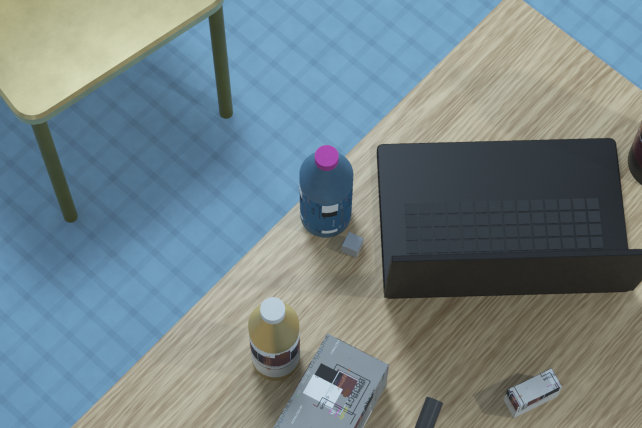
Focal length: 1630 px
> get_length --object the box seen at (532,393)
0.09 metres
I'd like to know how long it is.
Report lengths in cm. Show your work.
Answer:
True size = 9.0 cm (given)
There's nothing to calculate: the length is 9.0 cm.
